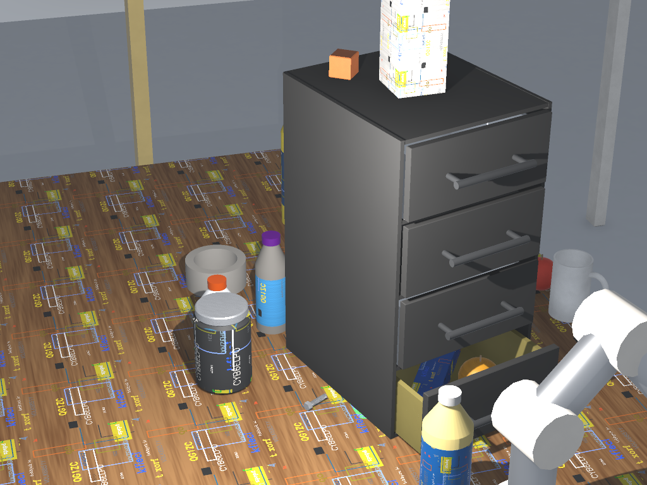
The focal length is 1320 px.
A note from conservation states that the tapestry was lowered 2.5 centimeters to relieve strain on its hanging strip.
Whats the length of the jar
The span of the jar along its longest direction is 16 centimeters.
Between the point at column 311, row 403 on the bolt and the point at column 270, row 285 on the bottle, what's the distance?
In the real scene, the point at column 311, row 403 on the bolt and the point at column 270, row 285 on the bottle are separated by 24 centimeters, point to point.
